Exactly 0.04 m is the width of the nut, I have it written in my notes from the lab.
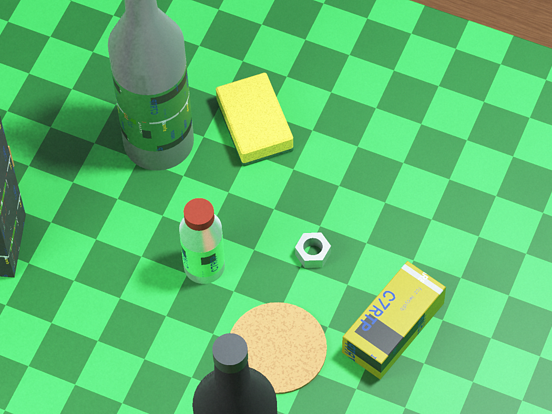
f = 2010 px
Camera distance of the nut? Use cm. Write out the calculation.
Real size = 4.0 cm (given)
Opposite edges: (295, 250), (330, 250)
Size in pixels = 330 − 295 = 35 px
Depth = focal length × real size / size in pixels = 2010 × 4.0 / 35 = 229.7 cm
